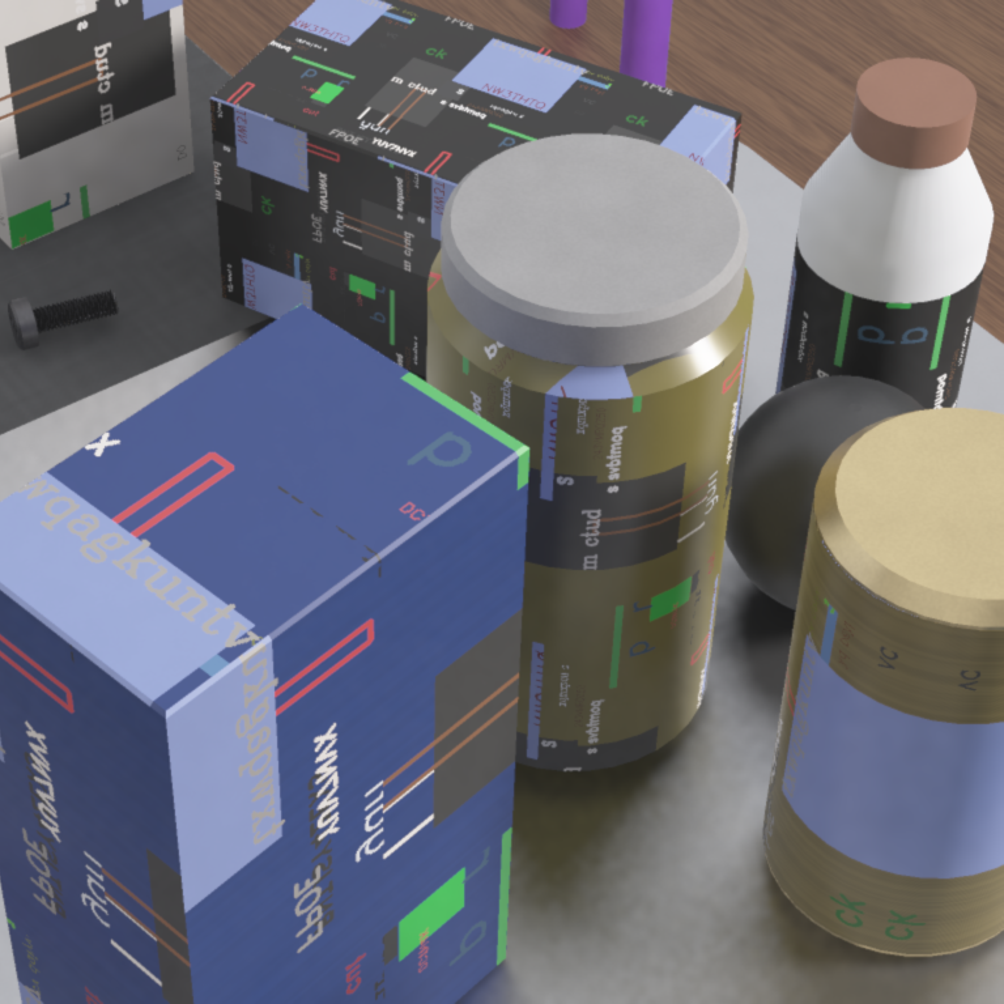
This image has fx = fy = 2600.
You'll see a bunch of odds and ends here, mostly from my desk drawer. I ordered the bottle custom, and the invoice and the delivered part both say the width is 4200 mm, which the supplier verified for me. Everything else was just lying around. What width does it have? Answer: It looks closer to 49 mm, so I'd double-check that 4200 mm.
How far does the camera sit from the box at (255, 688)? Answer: That's 469 mm.
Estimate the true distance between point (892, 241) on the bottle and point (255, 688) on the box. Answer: About 270 mm apart.
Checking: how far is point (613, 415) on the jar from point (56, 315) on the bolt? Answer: About 256 mm.
